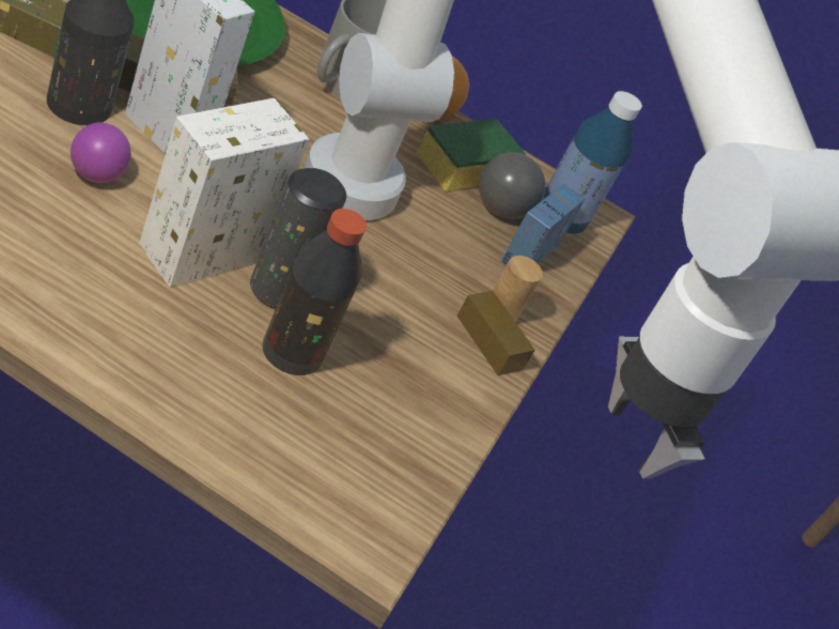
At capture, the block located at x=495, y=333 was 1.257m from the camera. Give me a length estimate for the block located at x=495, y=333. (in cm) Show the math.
Distance = 125.7 cm (as stated)
Edge pixels: (469, 295), (521, 369)
Size in pixels = √((521 - 469)² + (369 - 295)²) = 90 px
Focal length ≈ 1330 px
Physical size = distance × size in pixels / focal length = 125.7 × 90 / 1330 = 8.5 cm
